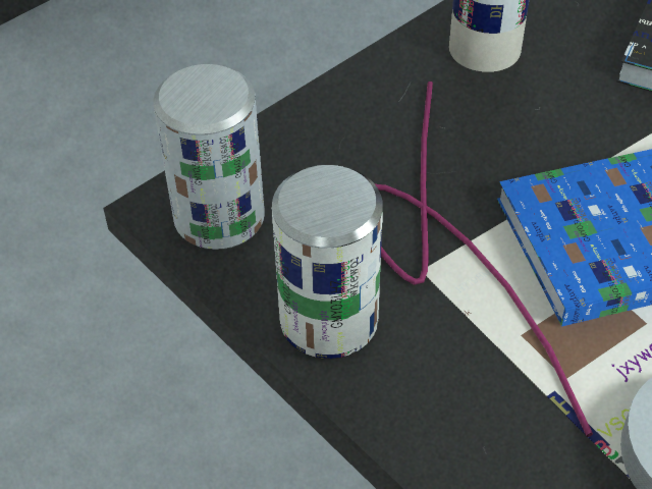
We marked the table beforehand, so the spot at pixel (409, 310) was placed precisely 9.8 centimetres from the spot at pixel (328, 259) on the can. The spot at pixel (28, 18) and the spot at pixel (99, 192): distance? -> Approx. 41.7 centimetres.
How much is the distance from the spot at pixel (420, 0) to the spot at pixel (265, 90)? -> Approx. 32.6 centimetres.
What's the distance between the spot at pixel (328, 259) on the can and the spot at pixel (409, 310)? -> 9.8 centimetres.
